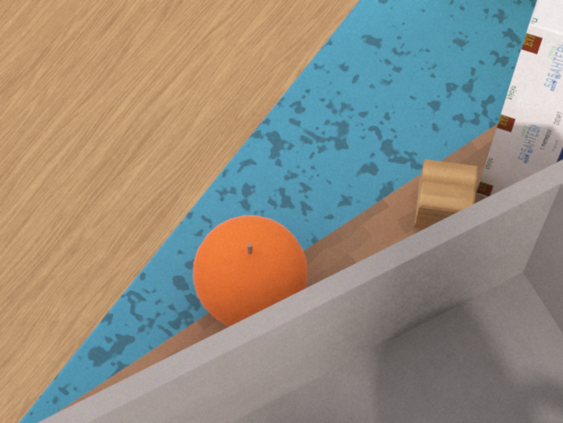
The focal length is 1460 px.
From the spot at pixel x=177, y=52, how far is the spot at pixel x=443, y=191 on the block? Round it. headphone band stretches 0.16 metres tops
About 1.17 metres
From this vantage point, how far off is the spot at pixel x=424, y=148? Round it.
About 0.87 metres
